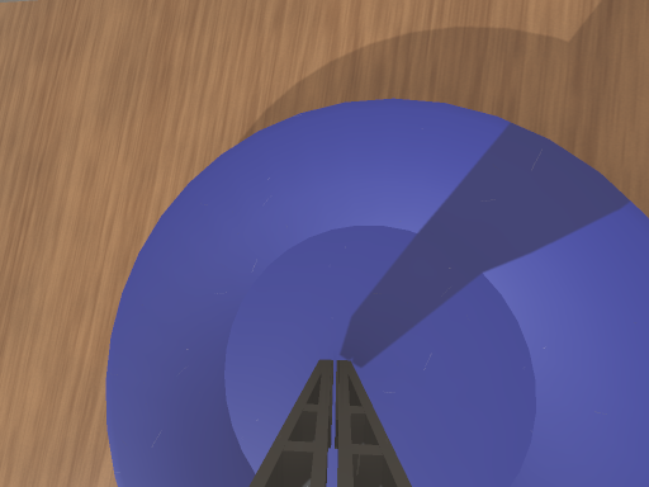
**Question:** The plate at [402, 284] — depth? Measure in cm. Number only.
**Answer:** 11.6

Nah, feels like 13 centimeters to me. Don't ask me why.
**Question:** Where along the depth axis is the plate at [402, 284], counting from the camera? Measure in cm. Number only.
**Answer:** 11.6

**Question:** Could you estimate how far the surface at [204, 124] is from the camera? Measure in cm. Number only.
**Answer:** 14.7

